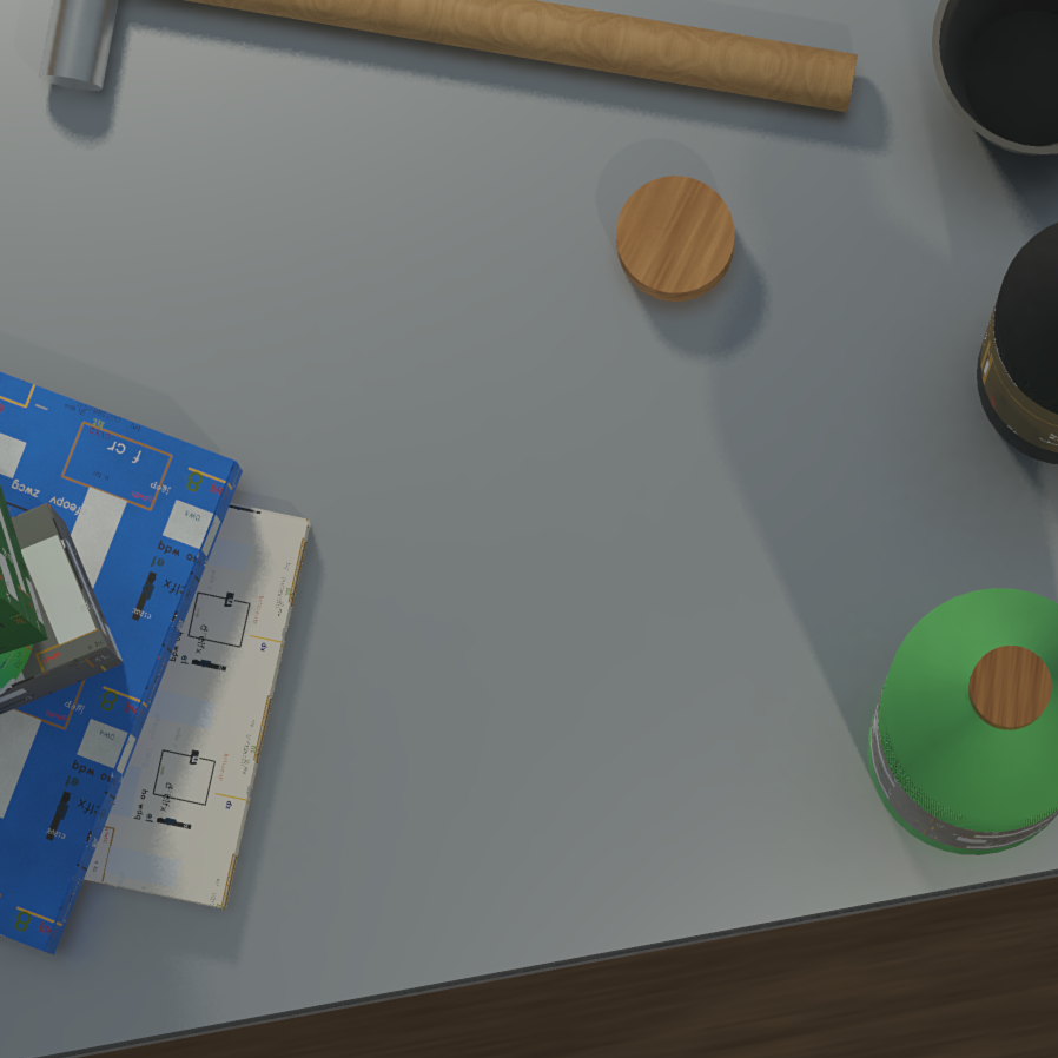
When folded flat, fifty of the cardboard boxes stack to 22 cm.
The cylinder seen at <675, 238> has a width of 5 cm.
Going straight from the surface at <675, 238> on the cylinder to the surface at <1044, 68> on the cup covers 17 cm.
